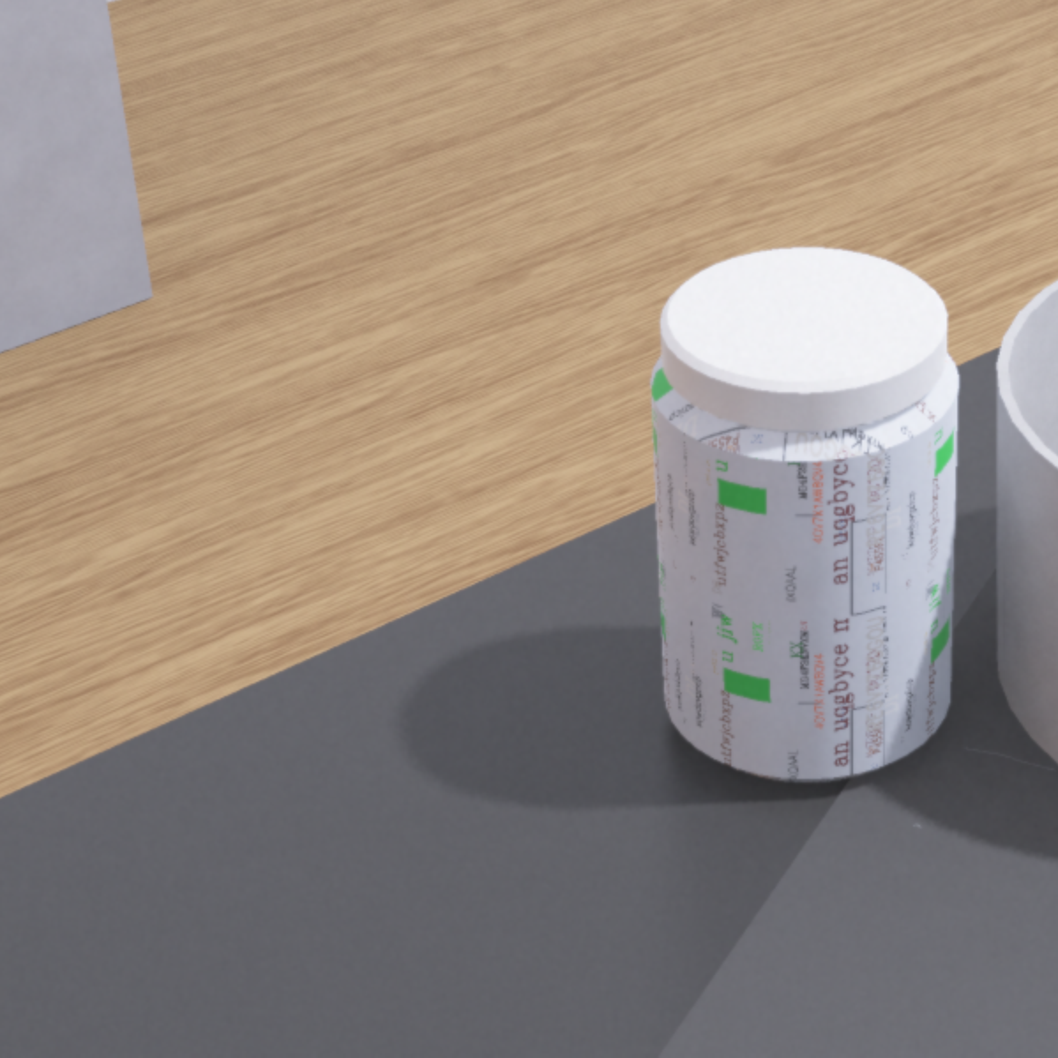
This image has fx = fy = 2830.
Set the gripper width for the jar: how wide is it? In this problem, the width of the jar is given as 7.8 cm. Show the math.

Real size = 7.8 cm, as given
There's nothing to calculate: the width is 7.8 cm.
